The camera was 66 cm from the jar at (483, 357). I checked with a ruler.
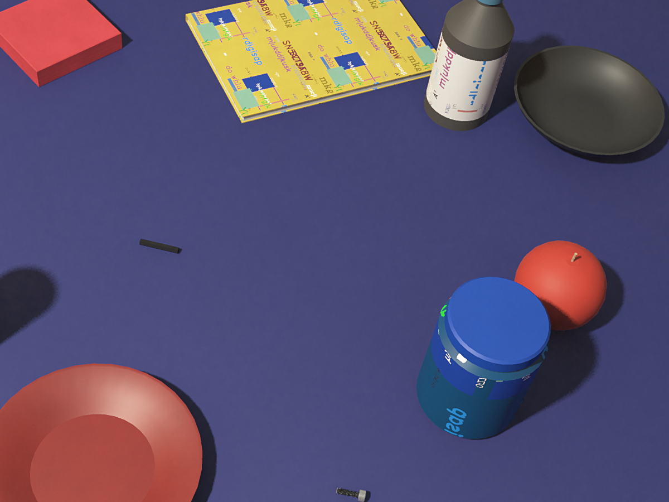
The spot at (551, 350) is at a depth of 79.2 cm.
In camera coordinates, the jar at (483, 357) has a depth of 66 cm.
